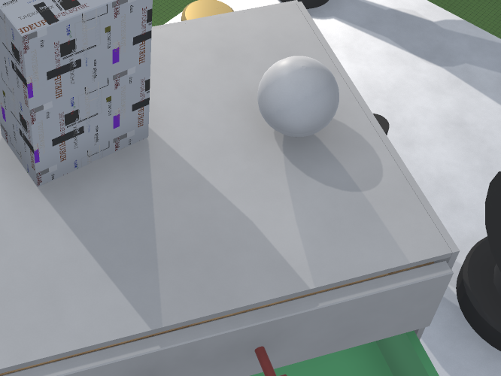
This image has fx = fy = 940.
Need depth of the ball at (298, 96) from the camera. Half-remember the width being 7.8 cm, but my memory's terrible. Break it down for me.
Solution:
Actual size: about 6.5 cm
Opposite edges: (269, 125), (327, 67)
Apparent size = sqrt((327 - 269)^2 + (125 - 67)^2) = 82 px
Depth = focal length * actual size / apparent size = 940 * 6.5 / 82 = 74.5 cm
